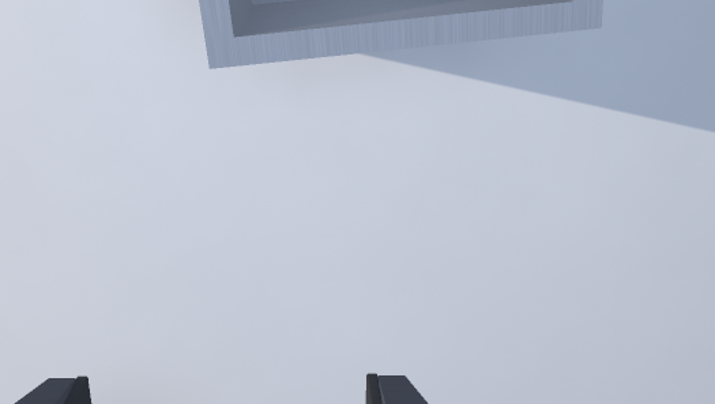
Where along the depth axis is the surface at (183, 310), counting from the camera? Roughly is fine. 11 in
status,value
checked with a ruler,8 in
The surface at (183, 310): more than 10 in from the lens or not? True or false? false
